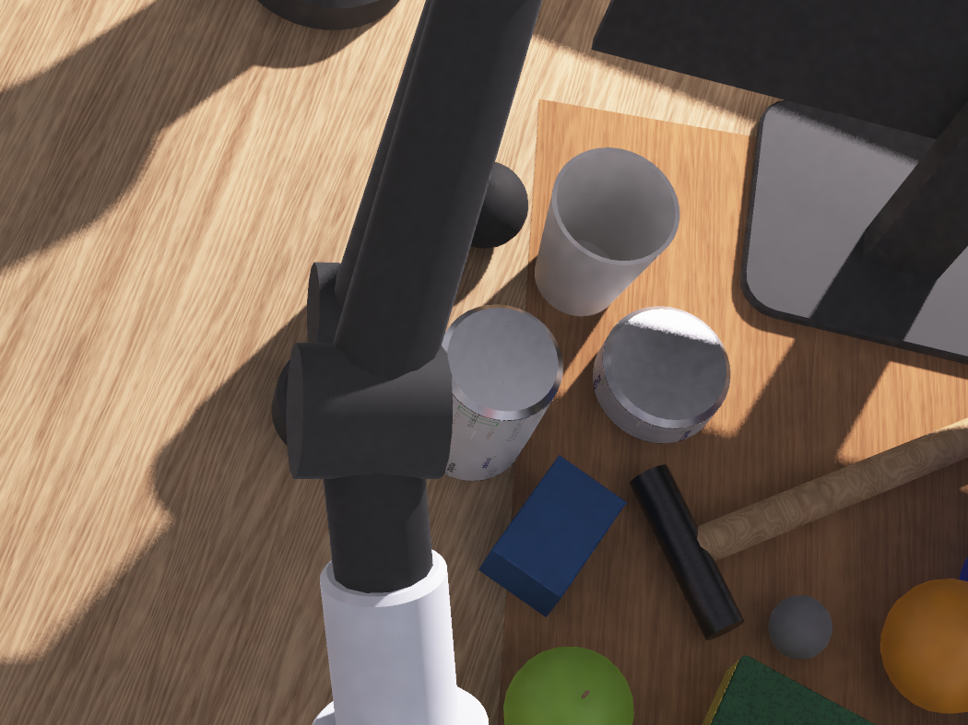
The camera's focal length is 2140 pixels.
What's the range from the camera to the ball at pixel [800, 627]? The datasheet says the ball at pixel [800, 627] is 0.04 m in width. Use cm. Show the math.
True size ≈ 4.0 cm (given)
Edges: (777, 604), (823, 650)
Apparent size = √((823 − 777)² + (650 − 604)²) = 65 px
Distance = focal length × true size / apparent size = 2140 × 4.0 / 65 = 131.7 cm
